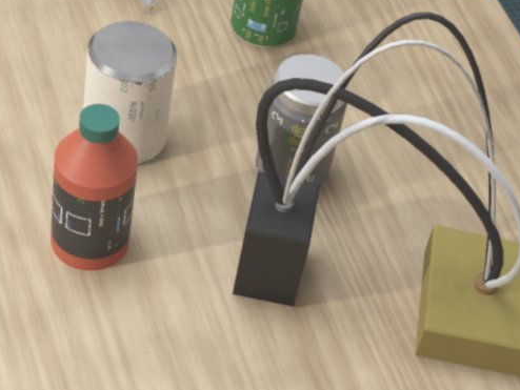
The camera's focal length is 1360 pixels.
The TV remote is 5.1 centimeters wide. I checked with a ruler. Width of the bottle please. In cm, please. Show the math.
Distance from the camera ≈ 105.7 cm
Edge pixels: (52, 185), (133, 189)
Apparent size = sqrt((133 - 52)^2 + (189 - 185)^2) = 81 px
Real size = distance from the camera * apparent size / focal length = 105.7 * 81 / 1360 = 6.3 cm
